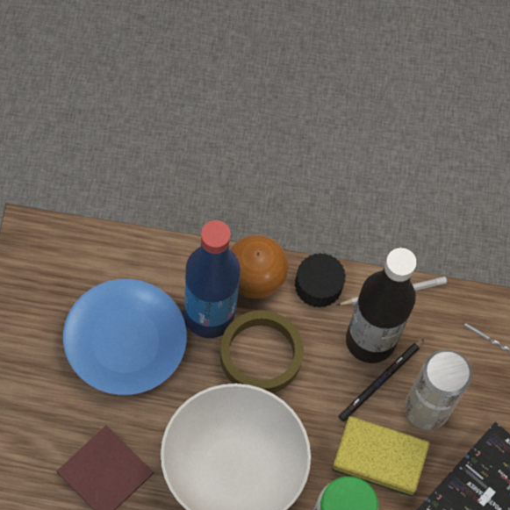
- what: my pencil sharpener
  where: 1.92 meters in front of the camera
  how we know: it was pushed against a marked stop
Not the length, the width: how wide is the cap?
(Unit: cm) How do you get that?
Distance ≈ 166.5 cm
Endpoints: (296, 272), (342, 287)
Size in pixels = sqrt((342 - 296)^2 + (287 - 272)^2) = 48 px
Focal length ≈ 1420 px
Actual size = distance * size in pixels / focal length = 166.5 * 48 / 1420 = 5.6 cm
